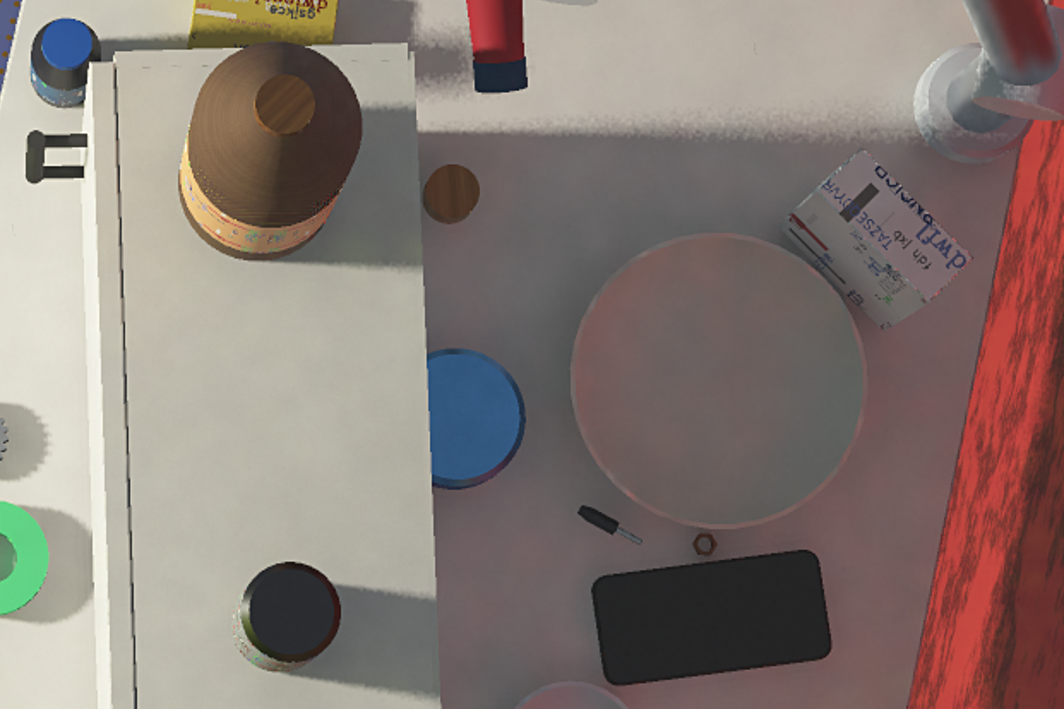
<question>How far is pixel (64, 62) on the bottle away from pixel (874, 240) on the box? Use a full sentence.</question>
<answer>As the crow flies, pixel (64, 62) on the bottle to pixel (874, 240) on the box is 0.49 meters.</answer>
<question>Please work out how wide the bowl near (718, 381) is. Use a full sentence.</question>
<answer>The width across the bowl near (718, 381) works out to 0.18 meters.</answer>
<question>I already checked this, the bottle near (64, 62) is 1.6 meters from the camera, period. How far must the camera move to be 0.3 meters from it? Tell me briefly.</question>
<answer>Going by the figure you gave, it's 1.3 meters.</answer>
